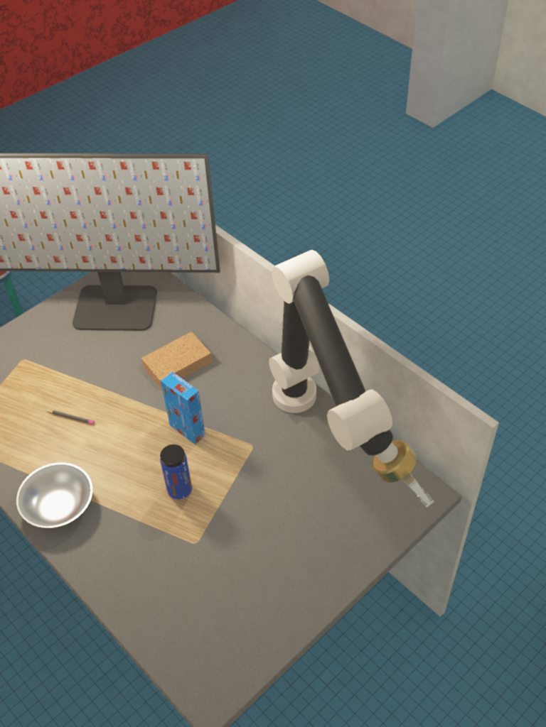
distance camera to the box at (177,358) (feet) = 7.5
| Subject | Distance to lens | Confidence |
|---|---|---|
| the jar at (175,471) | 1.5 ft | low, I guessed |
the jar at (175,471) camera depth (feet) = 6.4
